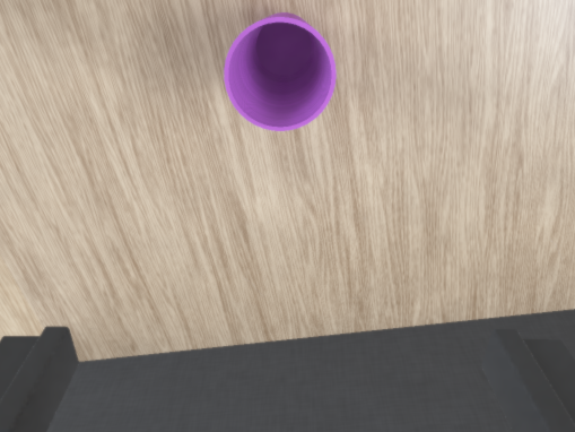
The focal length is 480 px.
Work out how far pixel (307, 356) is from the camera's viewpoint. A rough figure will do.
Pixel (307, 356) has a depth from the camera of 56 cm.
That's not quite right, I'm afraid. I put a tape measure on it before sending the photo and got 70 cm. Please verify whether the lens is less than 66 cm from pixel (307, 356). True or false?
false
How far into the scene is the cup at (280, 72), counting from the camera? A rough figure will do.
Along the camera's viewing axis, the cup at (280, 72) is 53 cm out.
